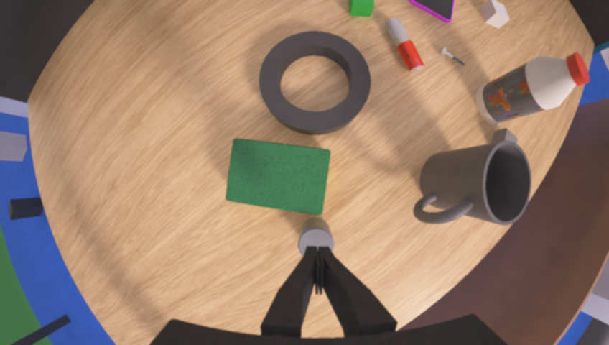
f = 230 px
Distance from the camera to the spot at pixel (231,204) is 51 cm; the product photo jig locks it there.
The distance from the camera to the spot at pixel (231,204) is 51 cm.
